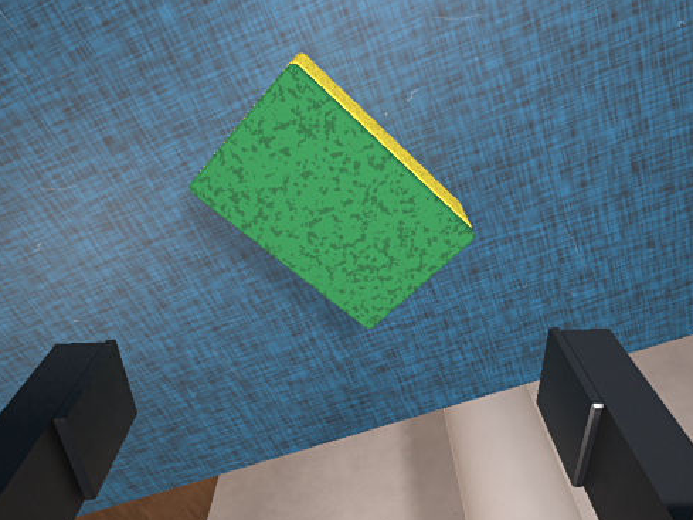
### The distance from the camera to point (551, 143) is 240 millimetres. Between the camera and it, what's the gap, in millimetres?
It's 240 millimetres away.

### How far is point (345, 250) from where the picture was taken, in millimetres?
That's 225 millimetres.

